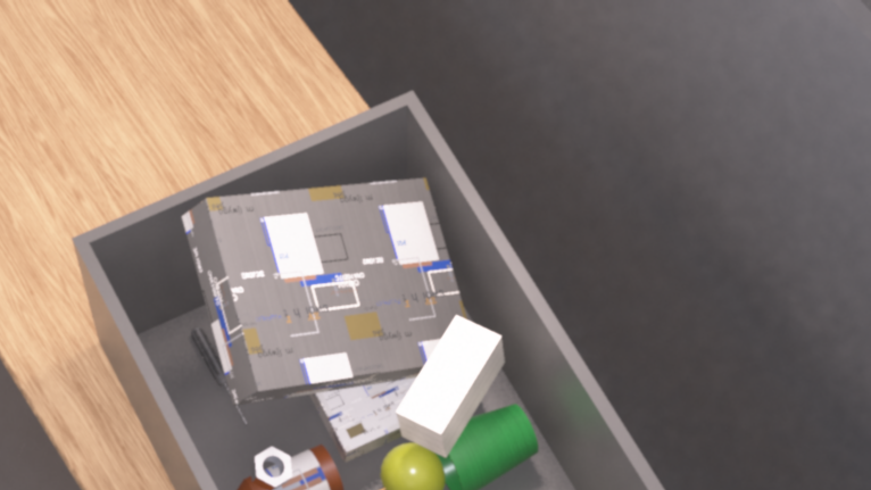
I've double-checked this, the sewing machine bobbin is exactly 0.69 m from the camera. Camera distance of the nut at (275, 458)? It's 2.34 m away.
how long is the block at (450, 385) Somewhere around 0.14 m.
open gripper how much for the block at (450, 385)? 0.07 m
